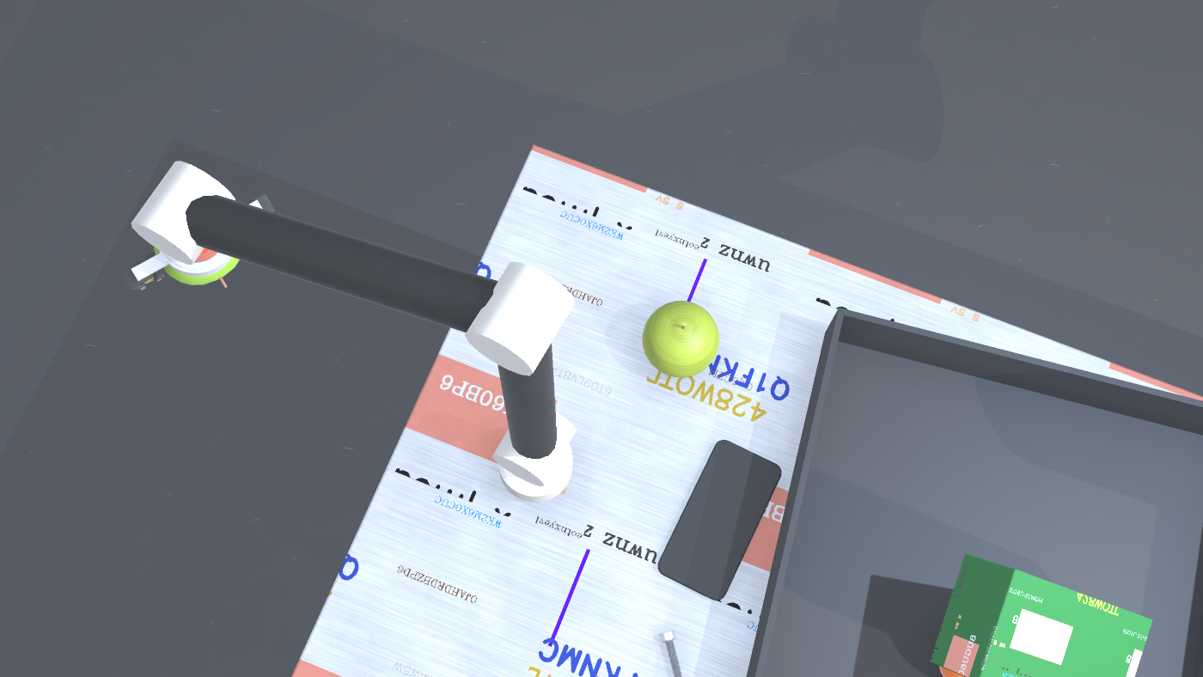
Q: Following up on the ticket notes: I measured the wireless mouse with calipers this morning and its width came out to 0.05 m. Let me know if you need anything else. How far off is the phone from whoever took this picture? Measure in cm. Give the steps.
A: True size ≈ 6.7 cm
Edge pixels: (687, 504), (753, 535)
Size in pixels = sqrt((753 - 687)^2 + (535 - 504)^2) = 73 px
Focal length ≈ 1500 px
Depth = focal length * true size / size in pixels = 1500 * 6.7 / 73 = 137.7 cm
